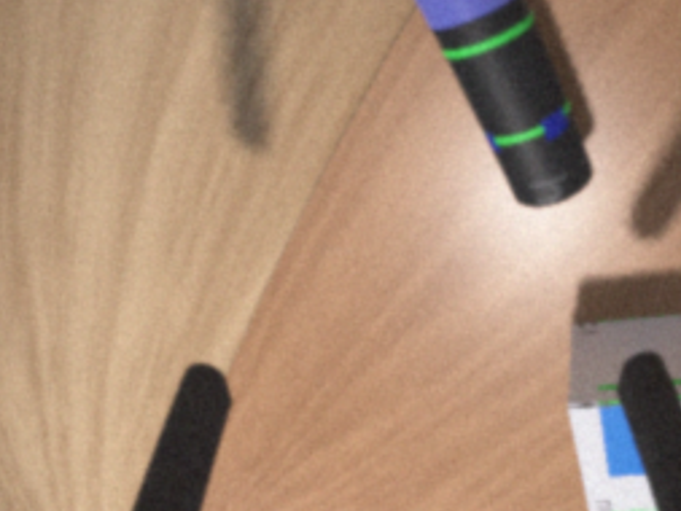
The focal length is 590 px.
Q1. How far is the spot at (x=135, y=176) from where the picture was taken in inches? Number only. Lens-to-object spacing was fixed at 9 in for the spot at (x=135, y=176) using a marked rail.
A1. 9

